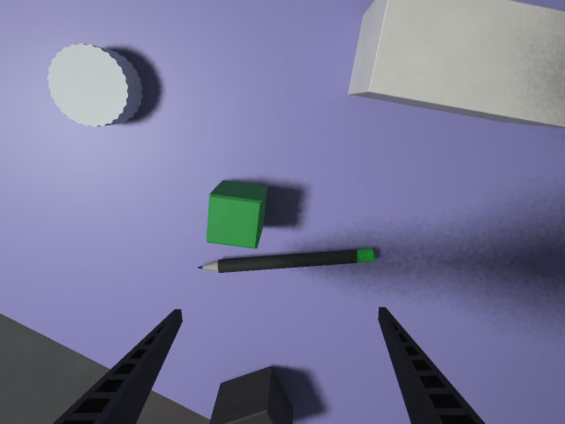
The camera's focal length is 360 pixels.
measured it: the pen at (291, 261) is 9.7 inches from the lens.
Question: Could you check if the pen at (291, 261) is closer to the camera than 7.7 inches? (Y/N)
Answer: N

